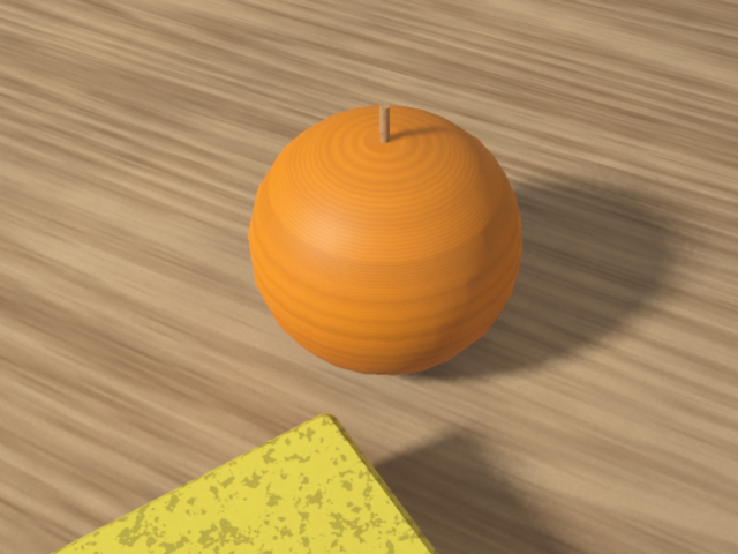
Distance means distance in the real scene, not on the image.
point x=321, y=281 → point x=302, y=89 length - 0.156 metres.
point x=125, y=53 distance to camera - 0.382 metres.
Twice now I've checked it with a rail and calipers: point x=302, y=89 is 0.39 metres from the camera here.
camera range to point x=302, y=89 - 0.39 metres.
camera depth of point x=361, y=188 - 0.24 metres.
